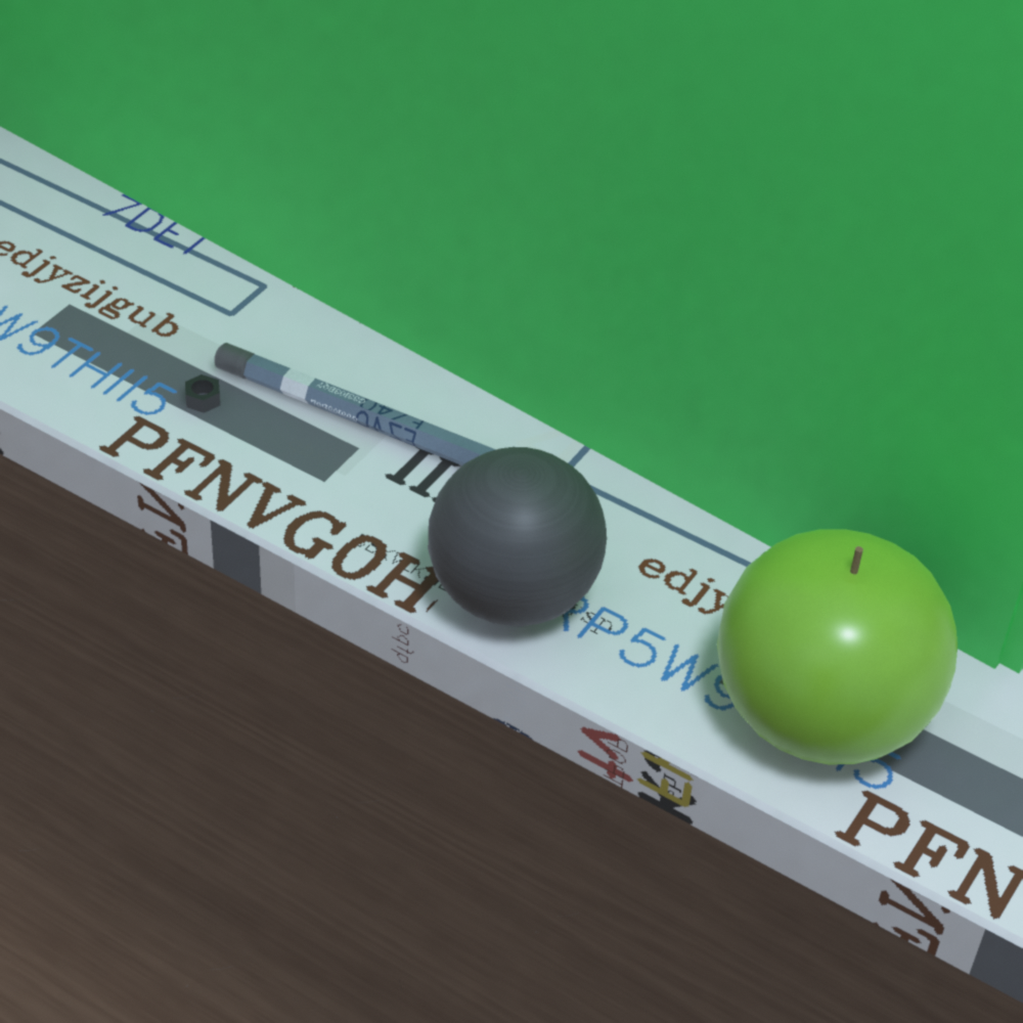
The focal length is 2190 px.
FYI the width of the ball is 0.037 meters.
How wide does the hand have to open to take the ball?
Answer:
0.037 meters
